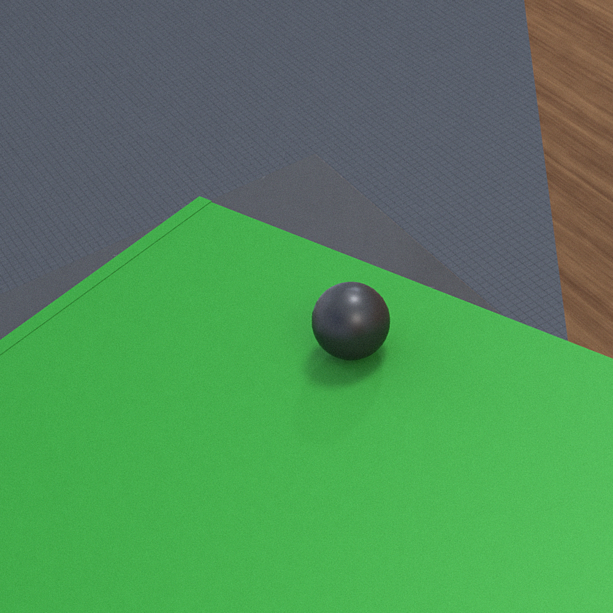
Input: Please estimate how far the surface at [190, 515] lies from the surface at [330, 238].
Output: About 0.593 m
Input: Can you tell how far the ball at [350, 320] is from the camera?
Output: About 0.809 m
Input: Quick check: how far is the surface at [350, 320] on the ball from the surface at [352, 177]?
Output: About 2.171 m
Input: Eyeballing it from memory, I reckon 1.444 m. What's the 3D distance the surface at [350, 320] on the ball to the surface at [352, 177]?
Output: About 2.171 m
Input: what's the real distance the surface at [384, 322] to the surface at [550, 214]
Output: About 1.978 m
